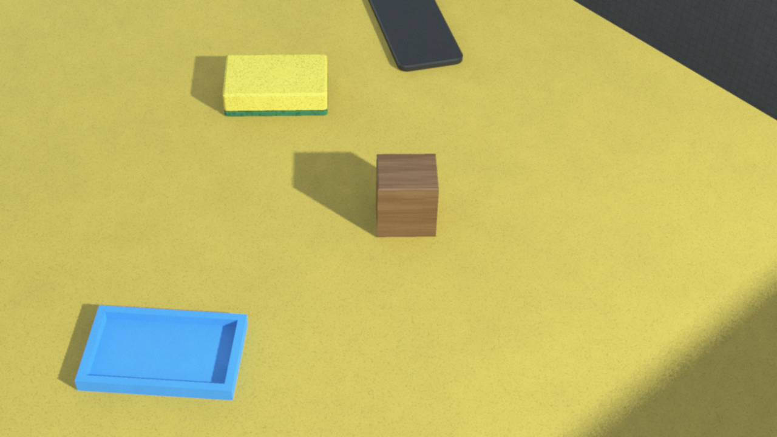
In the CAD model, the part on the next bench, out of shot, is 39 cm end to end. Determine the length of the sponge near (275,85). 9.8 cm
